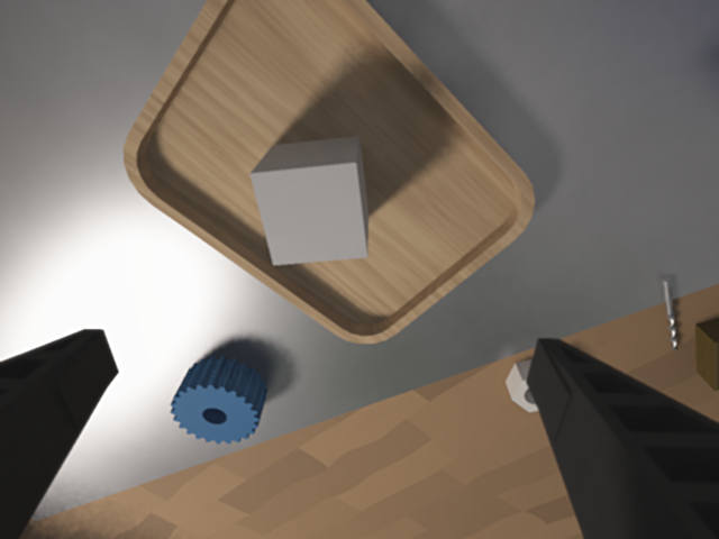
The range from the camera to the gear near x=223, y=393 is 22 cm.
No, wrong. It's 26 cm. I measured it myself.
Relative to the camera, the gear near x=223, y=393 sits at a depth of 26 cm.
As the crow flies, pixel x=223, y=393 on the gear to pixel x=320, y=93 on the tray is 19 cm.
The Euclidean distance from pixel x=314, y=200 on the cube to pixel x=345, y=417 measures 19 cm.
